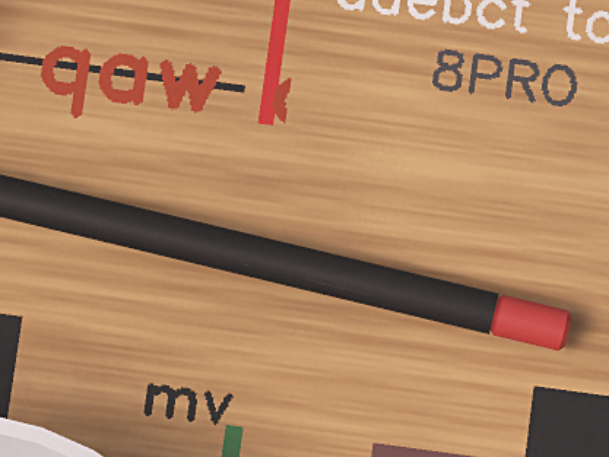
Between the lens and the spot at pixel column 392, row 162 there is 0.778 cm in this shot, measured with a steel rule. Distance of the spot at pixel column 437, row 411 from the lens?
About 0.769 m
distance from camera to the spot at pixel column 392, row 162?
About 0.778 m, going by the photo. Is 0.778 cm a typo?
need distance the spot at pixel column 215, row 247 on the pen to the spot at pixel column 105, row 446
About 0.044 m
